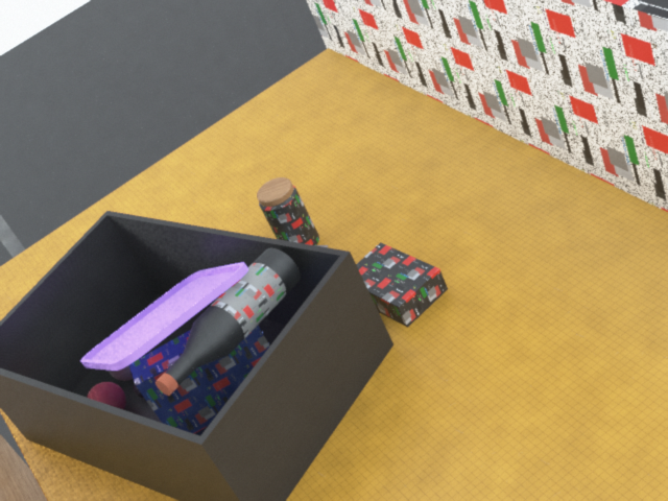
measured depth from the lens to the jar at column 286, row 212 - 6.8 feet
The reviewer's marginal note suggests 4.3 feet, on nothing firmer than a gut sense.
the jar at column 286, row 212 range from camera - 6.8 feet
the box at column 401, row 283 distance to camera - 6.2 feet
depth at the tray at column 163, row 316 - 6.1 feet
